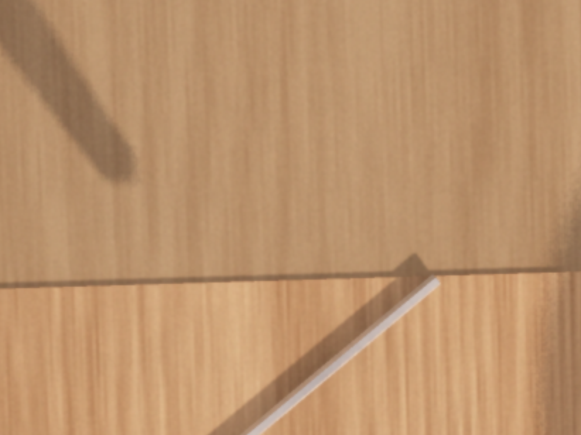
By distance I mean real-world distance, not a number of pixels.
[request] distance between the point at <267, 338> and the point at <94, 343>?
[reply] 4 cm or so.
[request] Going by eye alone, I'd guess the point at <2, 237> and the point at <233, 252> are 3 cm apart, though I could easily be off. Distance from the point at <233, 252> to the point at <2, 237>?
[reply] About 6 cm apart.
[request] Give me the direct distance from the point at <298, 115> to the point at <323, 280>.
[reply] I'd say 4 cm.
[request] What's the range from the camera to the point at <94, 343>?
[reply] 17 cm, roughly.
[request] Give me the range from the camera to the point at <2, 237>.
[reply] About 17 cm.
